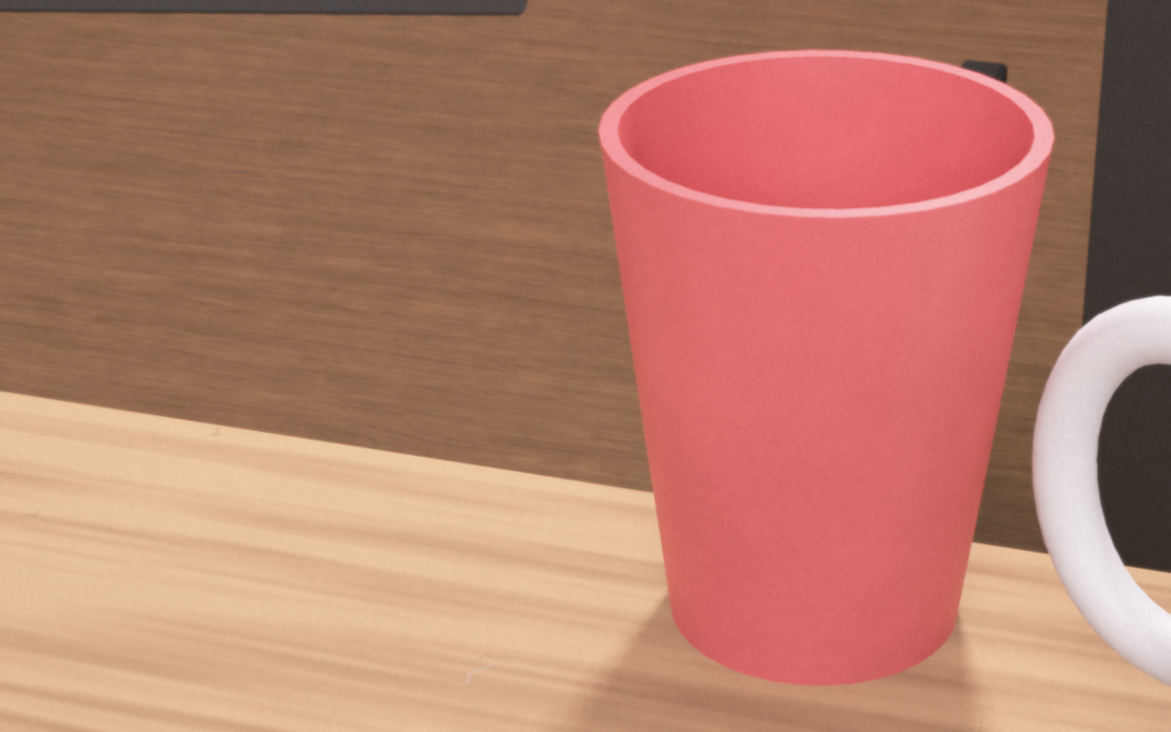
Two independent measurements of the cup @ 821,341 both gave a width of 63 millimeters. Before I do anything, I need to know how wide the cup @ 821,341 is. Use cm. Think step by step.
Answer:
Physical size: about 6.3 cm, as given
There's nothing to calculate: the width is 6.3 cm.
